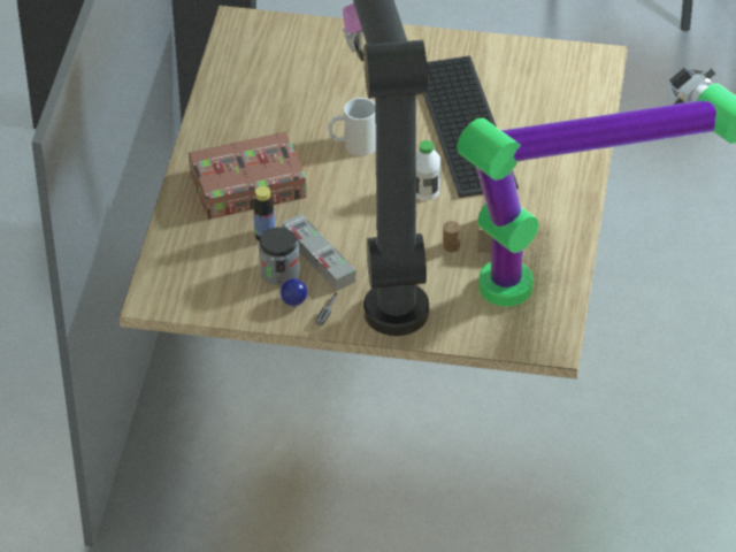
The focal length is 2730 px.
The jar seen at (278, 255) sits 5.5 m from the camera.
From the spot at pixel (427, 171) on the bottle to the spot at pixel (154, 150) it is 0.8 m.
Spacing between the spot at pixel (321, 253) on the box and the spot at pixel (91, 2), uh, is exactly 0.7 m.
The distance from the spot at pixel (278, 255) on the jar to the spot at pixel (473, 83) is 0.7 m.
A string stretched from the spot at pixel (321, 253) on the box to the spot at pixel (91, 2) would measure 0.7 m.
